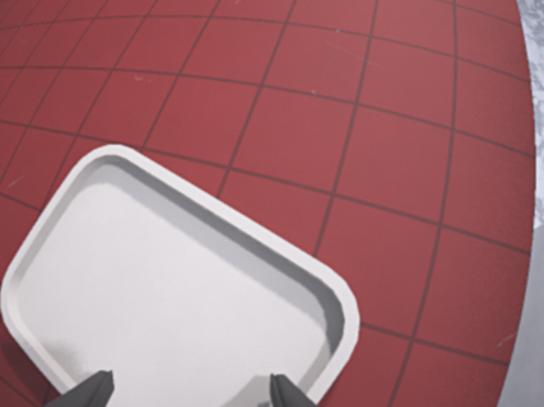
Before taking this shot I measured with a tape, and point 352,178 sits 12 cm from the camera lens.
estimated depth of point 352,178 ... 12 cm
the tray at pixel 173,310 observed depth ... 10.9 cm
